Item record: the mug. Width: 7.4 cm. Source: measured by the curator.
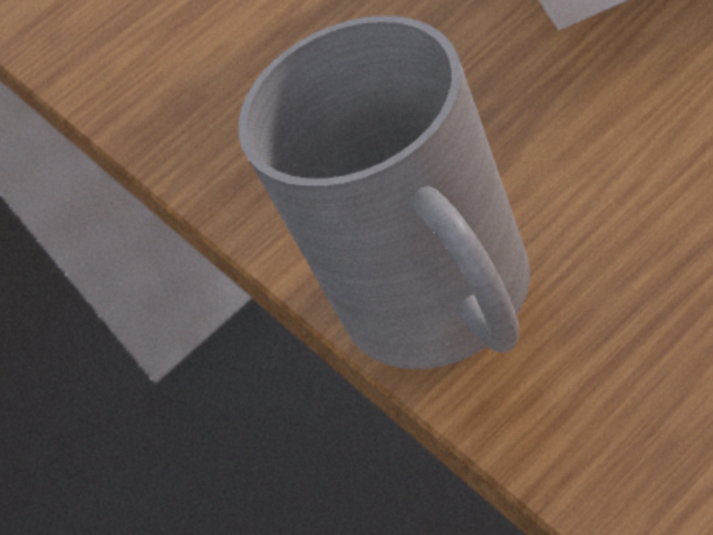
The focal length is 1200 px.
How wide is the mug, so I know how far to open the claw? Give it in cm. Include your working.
True size = 7.4 cm (as stated)
There's nothing to calculate: the width is 7.4 cm.
